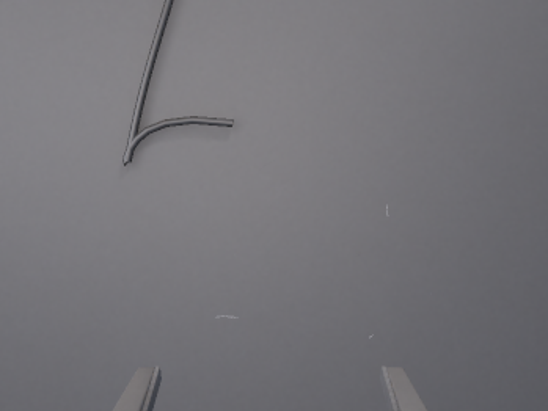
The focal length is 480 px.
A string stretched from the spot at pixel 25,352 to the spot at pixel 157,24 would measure 29.7cm.
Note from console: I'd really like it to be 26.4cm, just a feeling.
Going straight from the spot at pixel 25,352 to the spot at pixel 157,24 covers 29.7cm.
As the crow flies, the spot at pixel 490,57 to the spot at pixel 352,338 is 25.9cm.
